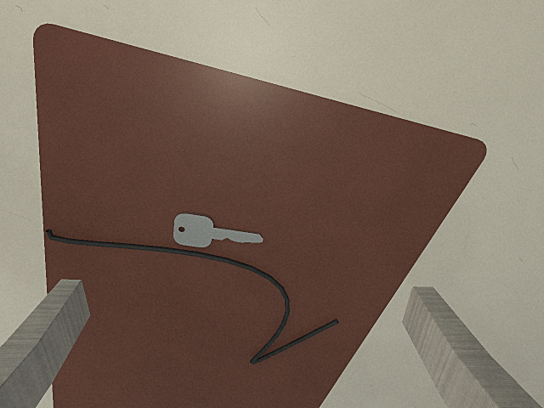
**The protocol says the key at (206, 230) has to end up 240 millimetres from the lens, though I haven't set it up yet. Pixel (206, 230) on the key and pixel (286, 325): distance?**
roughly 103 millimetres

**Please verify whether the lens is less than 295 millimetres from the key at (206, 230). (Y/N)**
Y

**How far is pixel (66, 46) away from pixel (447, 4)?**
roughly 174 millimetres

